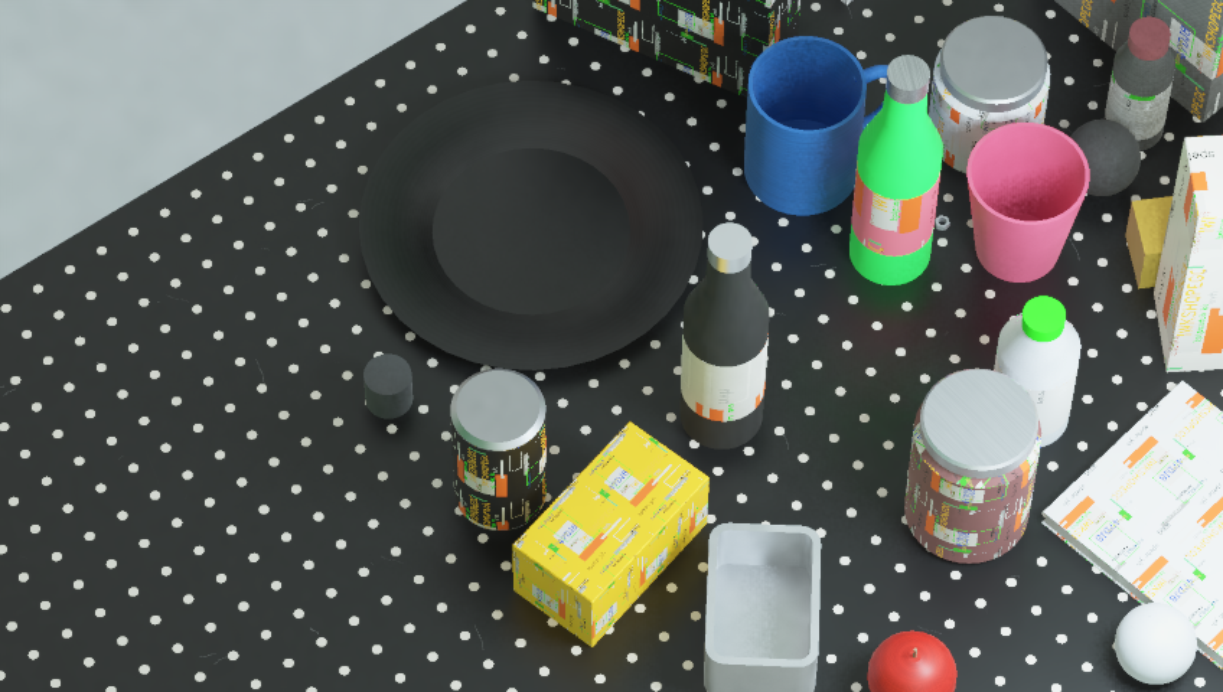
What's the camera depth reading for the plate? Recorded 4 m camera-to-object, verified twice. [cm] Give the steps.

Distance from the camera ≈ 400.0 cm (from the question)
So the depth is 400.0 cm.
